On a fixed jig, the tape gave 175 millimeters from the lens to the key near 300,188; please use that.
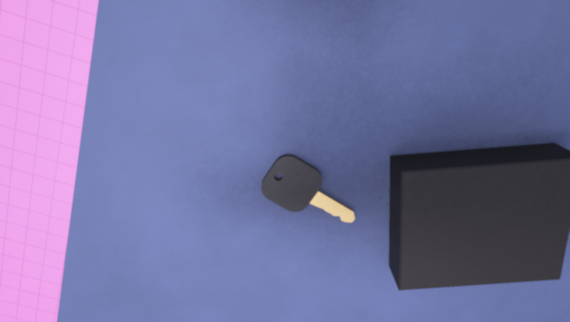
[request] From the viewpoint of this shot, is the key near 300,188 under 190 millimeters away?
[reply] yes
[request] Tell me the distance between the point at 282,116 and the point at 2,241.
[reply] I get 146 millimeters.
